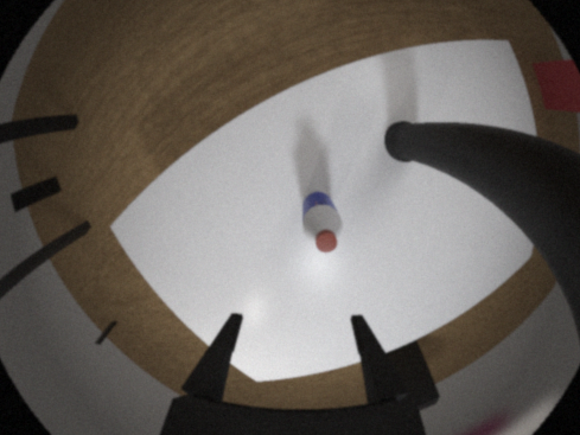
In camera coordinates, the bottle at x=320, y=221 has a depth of 28.9 centimeters.
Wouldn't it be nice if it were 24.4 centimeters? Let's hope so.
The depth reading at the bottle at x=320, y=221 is 28.9 centimeters.
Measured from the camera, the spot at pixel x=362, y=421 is 4.4 centimeters away.
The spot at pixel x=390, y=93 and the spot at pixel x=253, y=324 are 74.4 centimeters apart.
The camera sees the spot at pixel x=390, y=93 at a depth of 33.2 centimeters.
